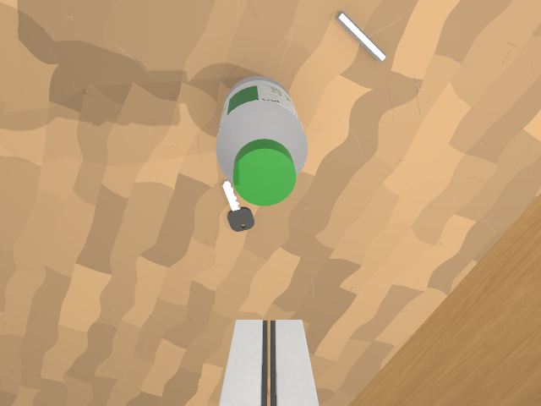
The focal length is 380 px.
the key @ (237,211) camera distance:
0.316 m.
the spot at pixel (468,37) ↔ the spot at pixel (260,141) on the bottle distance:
0.184 m.
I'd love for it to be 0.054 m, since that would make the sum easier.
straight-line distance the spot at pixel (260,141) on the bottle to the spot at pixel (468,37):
0.184 m.
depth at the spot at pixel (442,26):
0.259 m.
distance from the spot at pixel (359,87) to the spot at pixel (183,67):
0.125 m.
